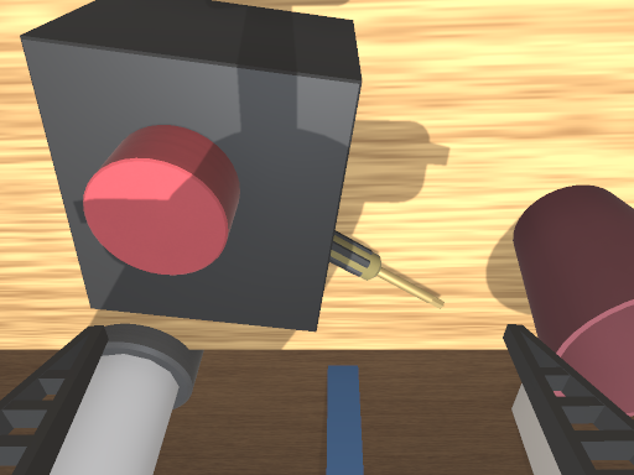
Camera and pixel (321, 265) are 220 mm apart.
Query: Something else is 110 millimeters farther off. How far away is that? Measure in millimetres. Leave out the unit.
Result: 330
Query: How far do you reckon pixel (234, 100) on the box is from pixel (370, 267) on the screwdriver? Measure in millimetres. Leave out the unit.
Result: 184
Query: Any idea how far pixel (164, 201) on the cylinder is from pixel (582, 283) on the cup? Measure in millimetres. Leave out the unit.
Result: 208
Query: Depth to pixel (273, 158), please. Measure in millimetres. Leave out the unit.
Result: 186
